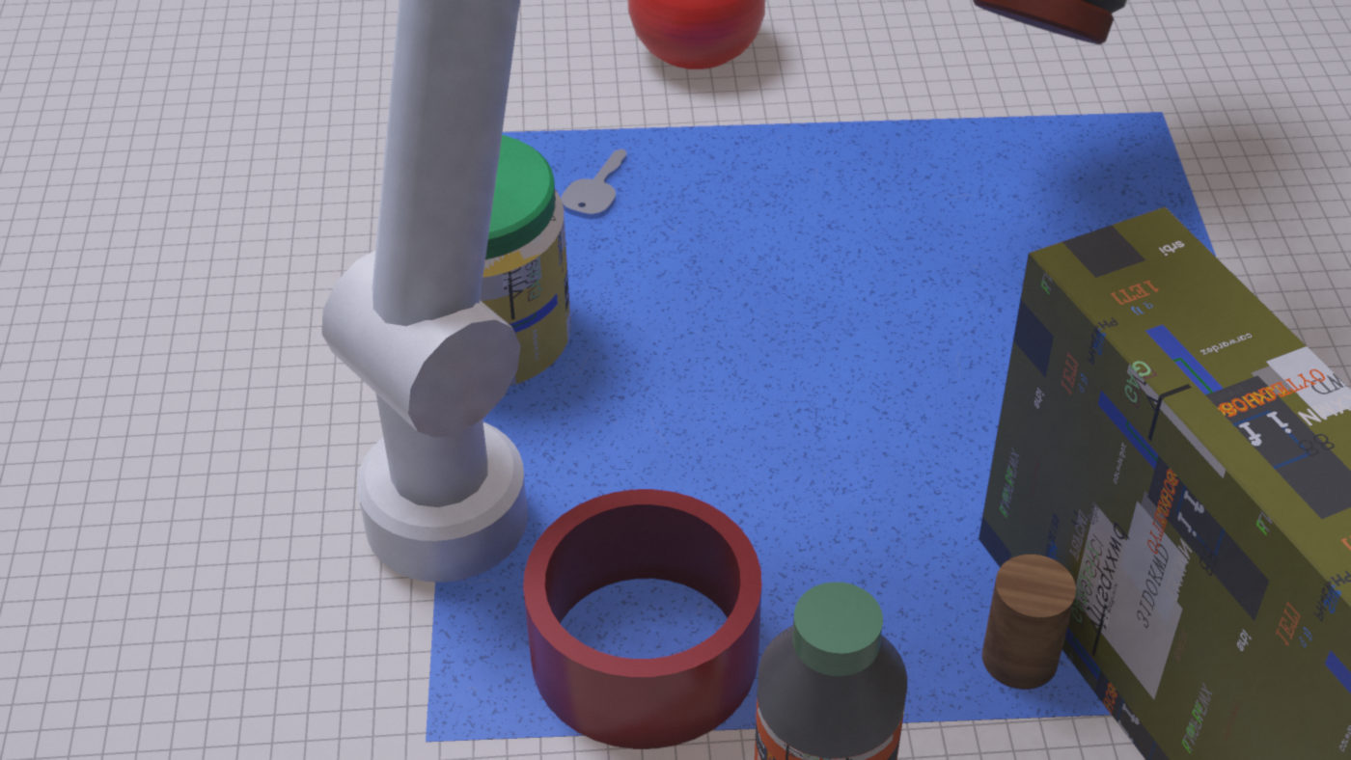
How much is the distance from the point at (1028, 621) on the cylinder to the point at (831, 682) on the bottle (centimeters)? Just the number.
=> 11.7
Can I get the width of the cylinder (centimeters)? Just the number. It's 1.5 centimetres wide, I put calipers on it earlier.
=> 1.5
